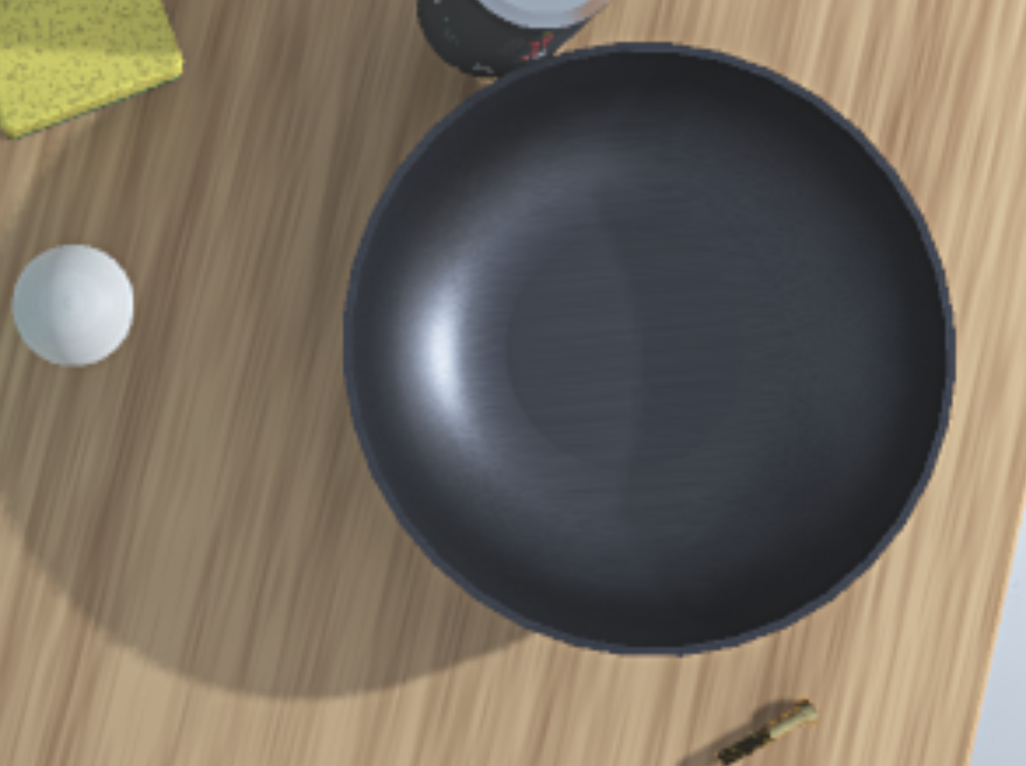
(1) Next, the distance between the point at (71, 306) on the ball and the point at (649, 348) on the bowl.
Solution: Roughly 8 inches in a straight line.
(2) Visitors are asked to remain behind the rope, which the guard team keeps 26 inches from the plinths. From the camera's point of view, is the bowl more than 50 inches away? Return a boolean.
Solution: false
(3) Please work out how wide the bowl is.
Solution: Probably around 8 inches.
